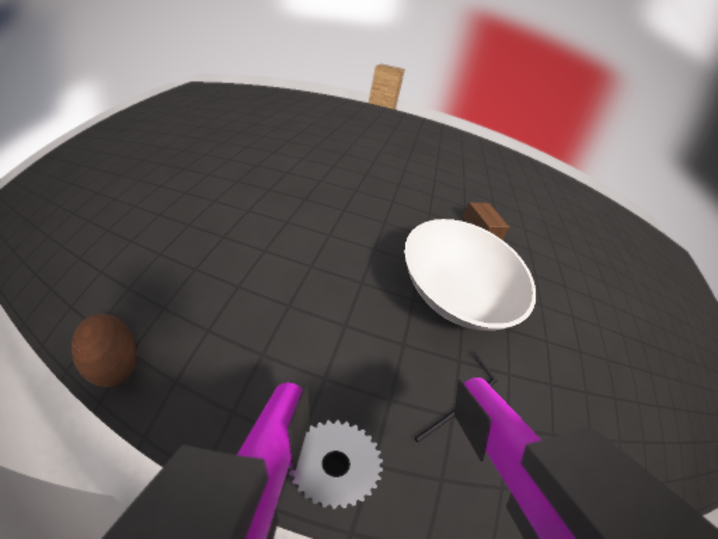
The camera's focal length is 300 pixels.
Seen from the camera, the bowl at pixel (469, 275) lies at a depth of 22 cm.
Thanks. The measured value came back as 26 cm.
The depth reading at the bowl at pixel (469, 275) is 26 cm.
